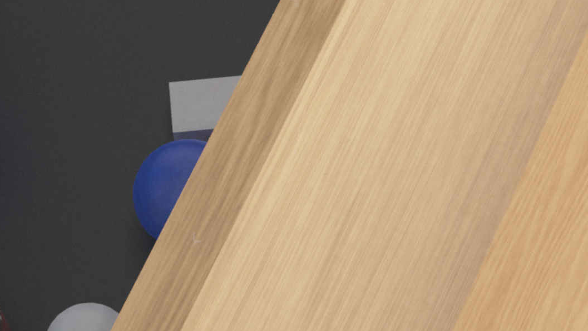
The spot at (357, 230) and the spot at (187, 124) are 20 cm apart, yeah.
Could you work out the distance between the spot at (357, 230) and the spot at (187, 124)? The stated value is 20 cm.
